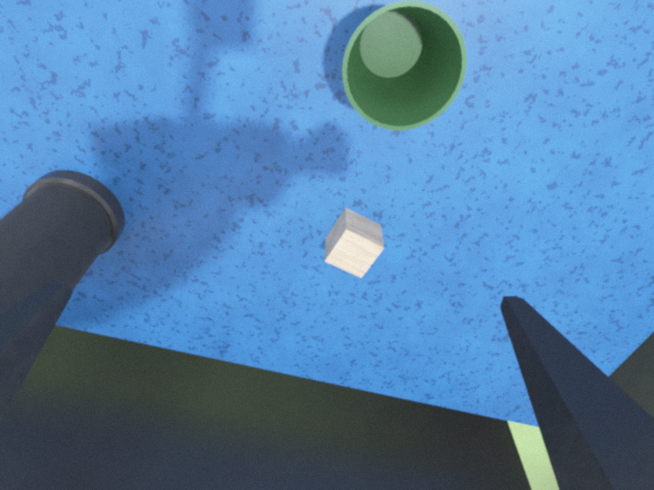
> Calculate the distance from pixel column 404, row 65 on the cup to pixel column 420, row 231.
about 6.4 inches
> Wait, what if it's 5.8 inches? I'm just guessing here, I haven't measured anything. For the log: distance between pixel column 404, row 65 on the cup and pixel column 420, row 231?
about 6.4 inches
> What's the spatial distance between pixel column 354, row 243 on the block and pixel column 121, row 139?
about 9.1 inches
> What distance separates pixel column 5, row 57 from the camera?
about 14.4 inches
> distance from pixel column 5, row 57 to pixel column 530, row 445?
about 95.2 inches
